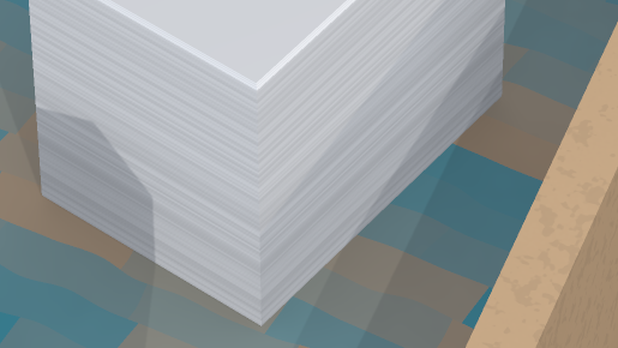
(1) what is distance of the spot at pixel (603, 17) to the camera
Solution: Maybe 83.2 cm.
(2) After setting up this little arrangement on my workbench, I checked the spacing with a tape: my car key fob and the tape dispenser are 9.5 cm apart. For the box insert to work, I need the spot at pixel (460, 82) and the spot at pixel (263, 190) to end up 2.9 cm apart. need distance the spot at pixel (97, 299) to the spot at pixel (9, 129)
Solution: ~4.1 cm
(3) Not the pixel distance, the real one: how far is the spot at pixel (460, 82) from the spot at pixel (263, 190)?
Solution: My estimate is 5.5 cm.
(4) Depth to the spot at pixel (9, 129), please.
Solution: Approximately 81.5 cm.
